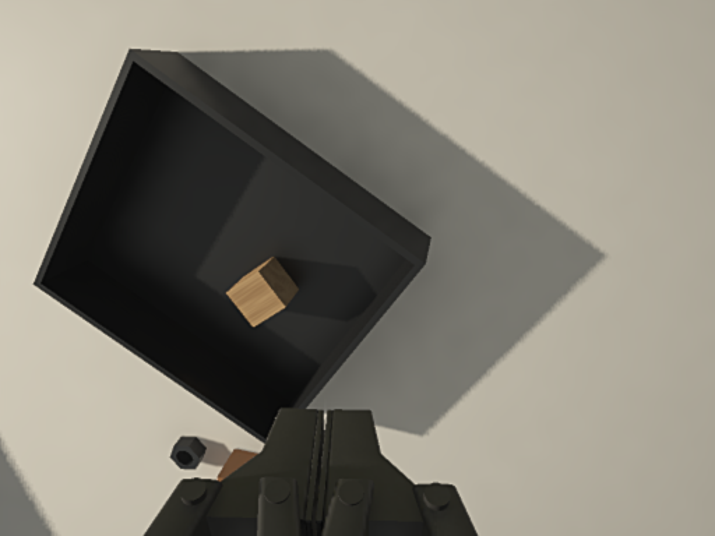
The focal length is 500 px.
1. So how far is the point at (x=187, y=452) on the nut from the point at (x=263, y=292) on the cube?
8 inches
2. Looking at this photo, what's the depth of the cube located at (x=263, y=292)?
14 inches
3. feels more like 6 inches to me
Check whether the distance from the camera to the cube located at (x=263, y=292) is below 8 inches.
no
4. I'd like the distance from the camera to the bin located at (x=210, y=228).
15 inches
